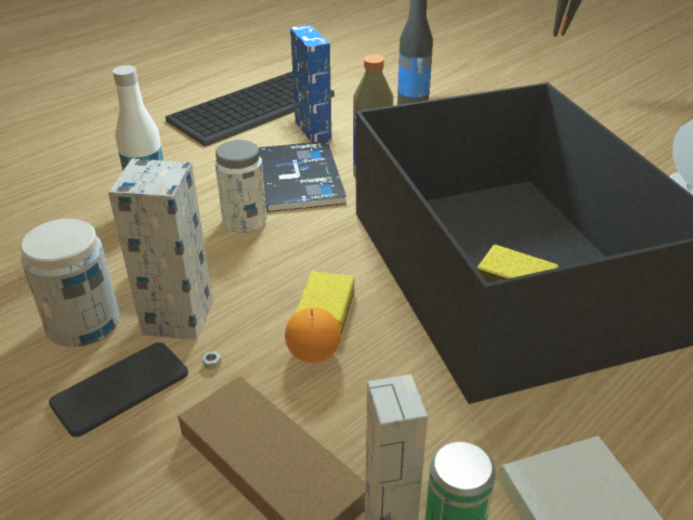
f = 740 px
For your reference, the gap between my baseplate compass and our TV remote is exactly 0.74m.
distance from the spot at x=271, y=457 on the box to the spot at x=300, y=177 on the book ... 0.56m.
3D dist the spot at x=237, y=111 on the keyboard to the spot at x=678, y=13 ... 1.15m.
